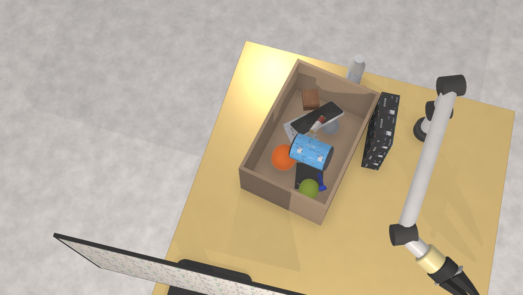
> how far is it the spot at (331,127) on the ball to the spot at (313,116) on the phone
Around 0.07 m, point to point.
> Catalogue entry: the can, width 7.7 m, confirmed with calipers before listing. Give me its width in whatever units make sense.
About 0.07 m, going by the photo. Is 7.7 m a typo?
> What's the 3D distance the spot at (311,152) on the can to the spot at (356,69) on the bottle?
Estimated: 0.34 m.
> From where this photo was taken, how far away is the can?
It's 1.54 m away.
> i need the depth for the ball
It's 1.69 m away.
